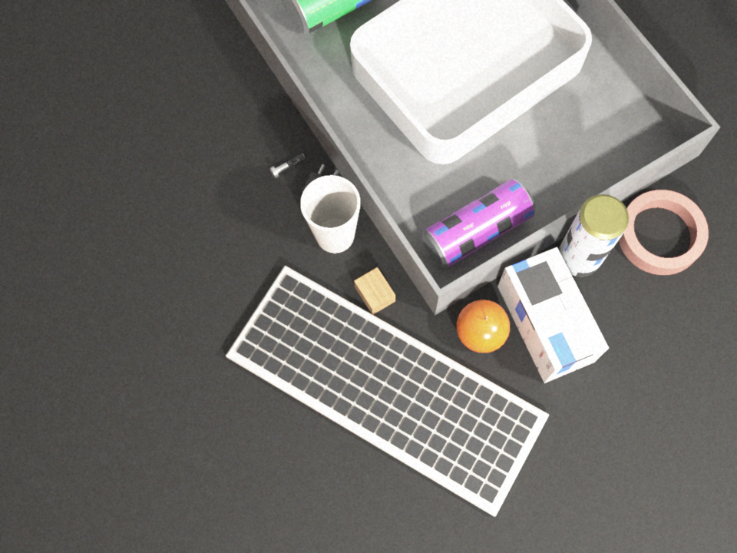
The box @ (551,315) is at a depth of 38.2 inches.
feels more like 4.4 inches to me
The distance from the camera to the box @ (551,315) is 38.2 inches.
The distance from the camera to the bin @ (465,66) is 45.2 inches.
